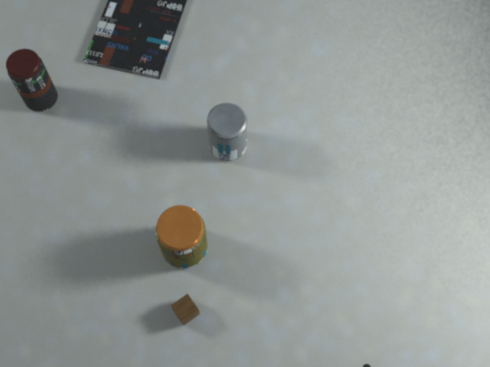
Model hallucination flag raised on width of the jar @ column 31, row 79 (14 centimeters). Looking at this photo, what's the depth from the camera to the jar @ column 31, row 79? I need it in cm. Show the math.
Actual span ≈ 6.6 cm
Edges: (15, 88), (47, 72)
Apparent span = √((47 - 15)² + (88 - 72)²) = 36 px
Focal length ≈ 670 px
Depth = focal length · actual span / apparent span = 670 · 6.6 / 36 = 122.8 cm
